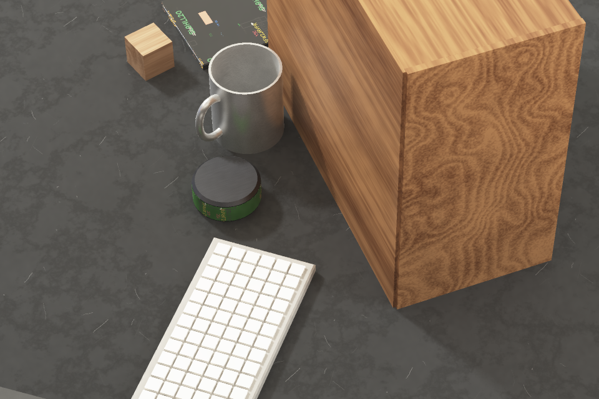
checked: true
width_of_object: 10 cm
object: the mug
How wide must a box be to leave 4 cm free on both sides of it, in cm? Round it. 18 cm.
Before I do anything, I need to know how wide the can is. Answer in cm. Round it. About 9 cm.
